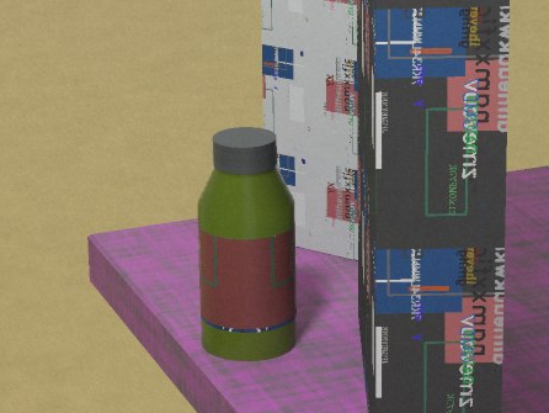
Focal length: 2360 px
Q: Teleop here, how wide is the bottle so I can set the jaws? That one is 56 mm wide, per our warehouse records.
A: 56 mm
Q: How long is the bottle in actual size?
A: approximately 137 mm
